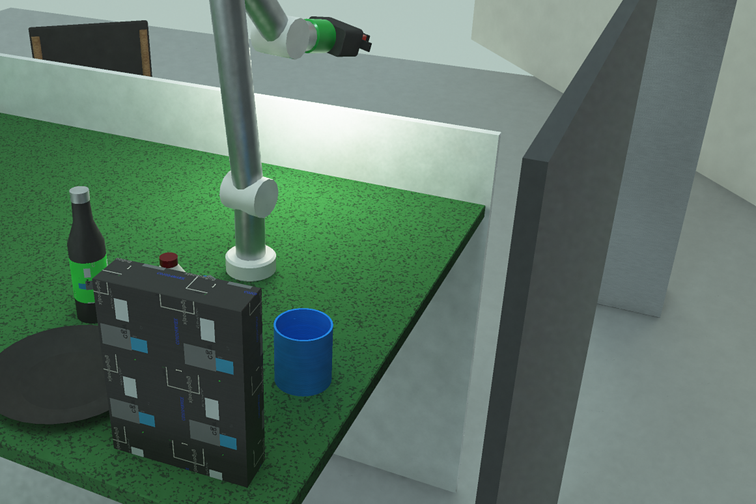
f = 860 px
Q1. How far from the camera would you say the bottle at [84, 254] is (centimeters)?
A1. 137.2 cm

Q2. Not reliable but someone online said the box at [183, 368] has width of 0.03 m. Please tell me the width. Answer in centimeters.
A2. 21 cm

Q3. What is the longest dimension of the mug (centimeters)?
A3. 13.2 cm

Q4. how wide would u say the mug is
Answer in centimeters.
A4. 8.4 cm

